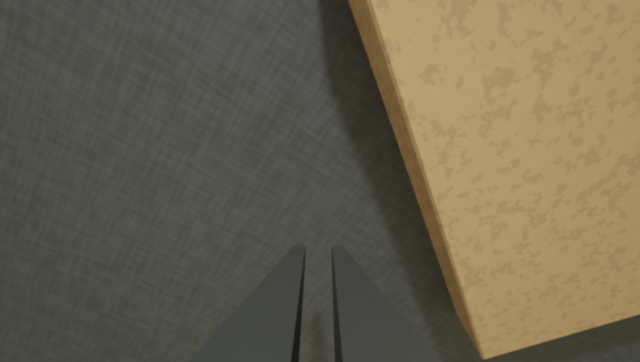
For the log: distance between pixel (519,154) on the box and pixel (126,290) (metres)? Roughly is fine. About 0.16m.
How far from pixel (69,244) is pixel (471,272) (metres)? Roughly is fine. About 0.16m.
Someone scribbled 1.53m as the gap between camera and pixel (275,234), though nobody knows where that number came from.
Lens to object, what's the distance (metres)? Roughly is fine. About 0.12m.
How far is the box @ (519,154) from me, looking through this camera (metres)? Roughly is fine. About 0.08m.
